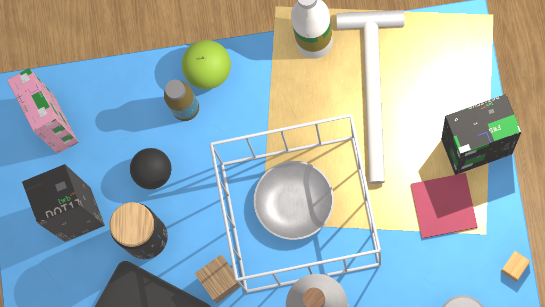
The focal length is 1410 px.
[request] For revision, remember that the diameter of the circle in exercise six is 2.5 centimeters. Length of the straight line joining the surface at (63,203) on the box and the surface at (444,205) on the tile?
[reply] roughly 60 centimeters
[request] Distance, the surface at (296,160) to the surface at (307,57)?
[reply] roughly 18 centimeters
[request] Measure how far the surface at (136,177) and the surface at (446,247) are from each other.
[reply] roughly 50 centimeters
